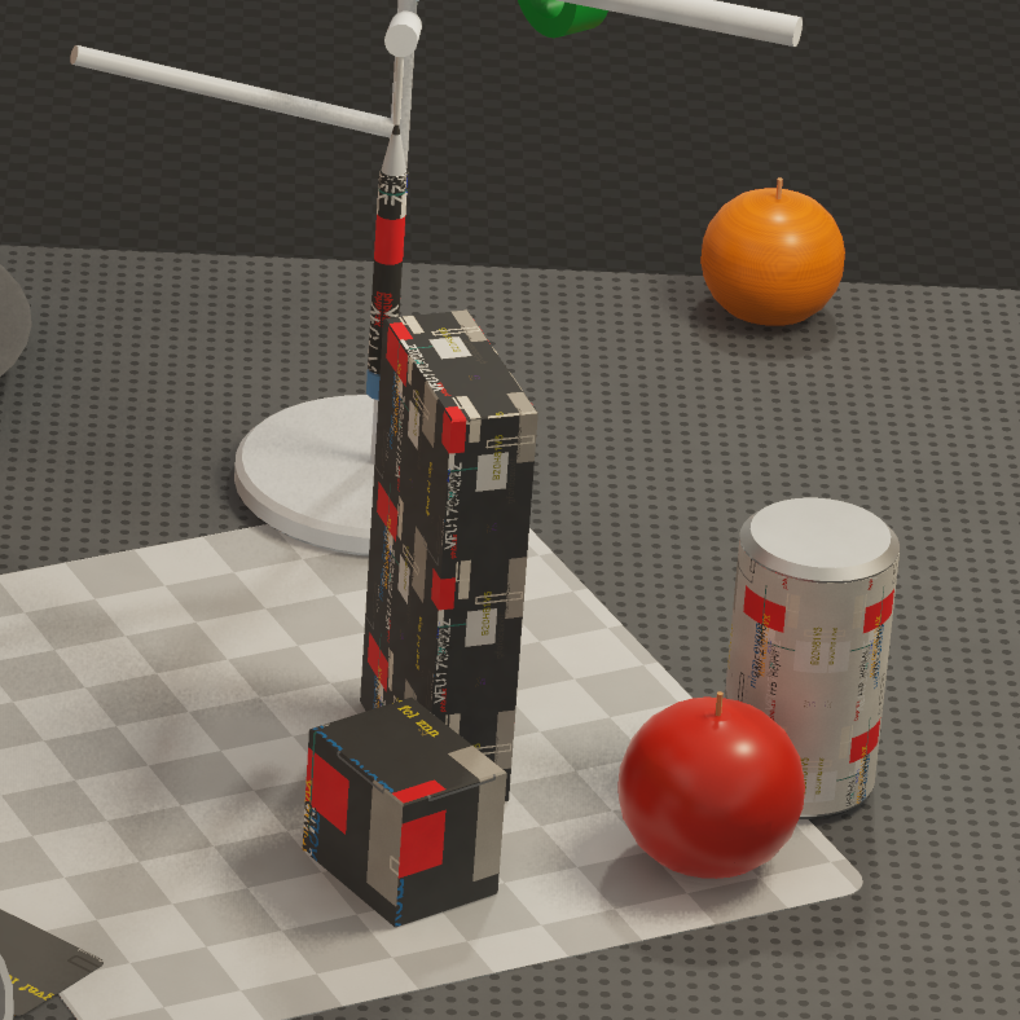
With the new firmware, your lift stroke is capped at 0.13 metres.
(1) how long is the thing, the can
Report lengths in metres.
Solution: 0.11
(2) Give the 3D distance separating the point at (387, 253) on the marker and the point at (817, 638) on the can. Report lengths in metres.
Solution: 0.24
